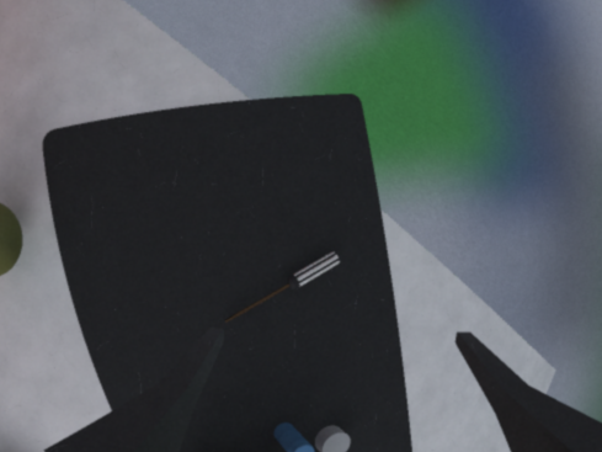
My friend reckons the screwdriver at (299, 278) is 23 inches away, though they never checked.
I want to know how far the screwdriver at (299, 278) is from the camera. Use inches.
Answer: 16.8 inches
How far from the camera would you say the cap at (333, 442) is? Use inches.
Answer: 17.4 inches
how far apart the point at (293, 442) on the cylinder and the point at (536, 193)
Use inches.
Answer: 74.2 inches
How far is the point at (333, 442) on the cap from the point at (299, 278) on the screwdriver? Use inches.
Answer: 9.1 inches
